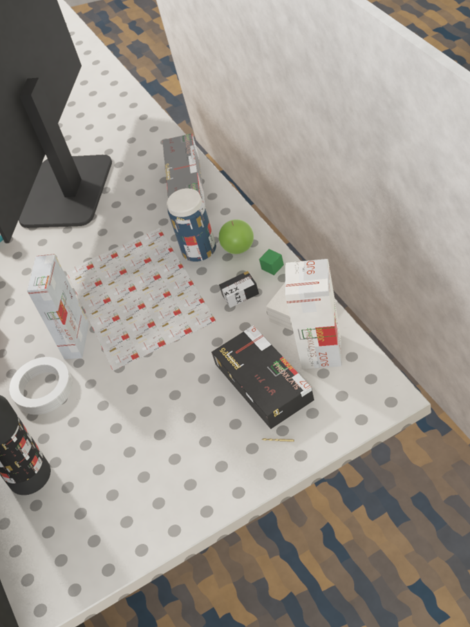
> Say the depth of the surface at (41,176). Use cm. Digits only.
207
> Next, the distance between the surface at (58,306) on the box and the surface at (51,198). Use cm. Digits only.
47
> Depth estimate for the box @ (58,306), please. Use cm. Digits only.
161
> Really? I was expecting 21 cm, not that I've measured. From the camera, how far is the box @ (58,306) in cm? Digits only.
161
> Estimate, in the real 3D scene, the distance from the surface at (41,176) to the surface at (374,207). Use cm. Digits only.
75
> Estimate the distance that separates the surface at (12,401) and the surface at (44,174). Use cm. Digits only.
61
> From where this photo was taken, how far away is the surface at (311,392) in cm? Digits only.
153
